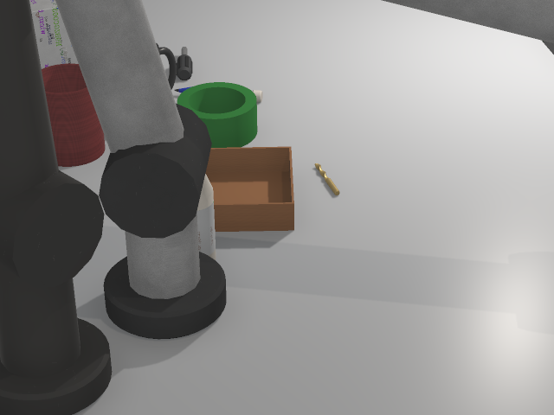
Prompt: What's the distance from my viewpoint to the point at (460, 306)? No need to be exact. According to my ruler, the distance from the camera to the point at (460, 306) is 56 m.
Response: That 56 m doesn't fit this picture. I'd estimate 56 inches.

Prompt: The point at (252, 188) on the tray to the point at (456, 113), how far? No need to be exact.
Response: It's about 13 inches.

